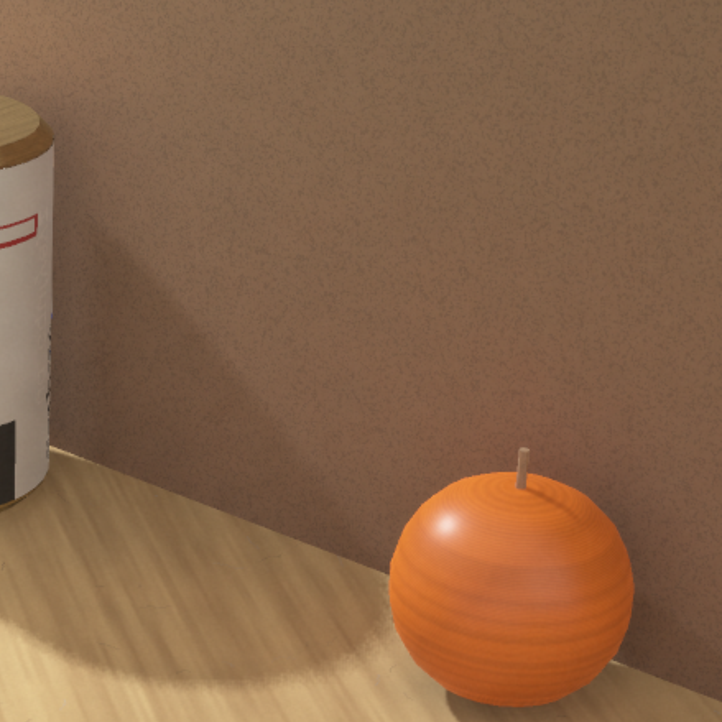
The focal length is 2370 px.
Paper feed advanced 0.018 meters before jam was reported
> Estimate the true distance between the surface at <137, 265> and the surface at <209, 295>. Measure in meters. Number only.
0.027
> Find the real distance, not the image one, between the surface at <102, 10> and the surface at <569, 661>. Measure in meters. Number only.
0.227
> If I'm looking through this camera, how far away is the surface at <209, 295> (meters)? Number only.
0.667
